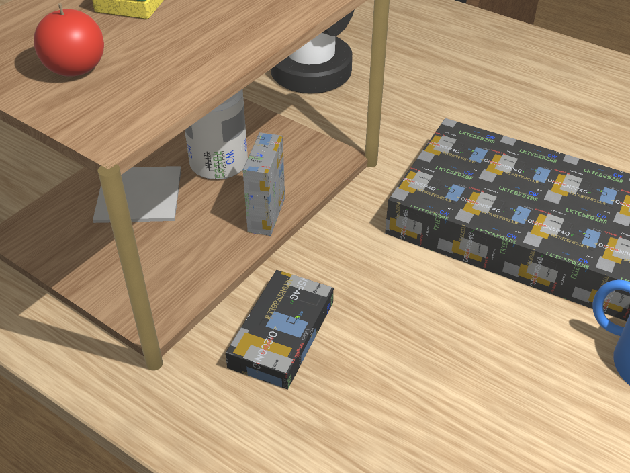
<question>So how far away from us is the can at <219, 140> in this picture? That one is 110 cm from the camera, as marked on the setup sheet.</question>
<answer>110 cm</answer>
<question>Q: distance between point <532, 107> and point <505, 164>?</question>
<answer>25.7 cm</answer>
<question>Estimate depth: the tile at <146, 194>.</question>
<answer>112.2 cm</answer>
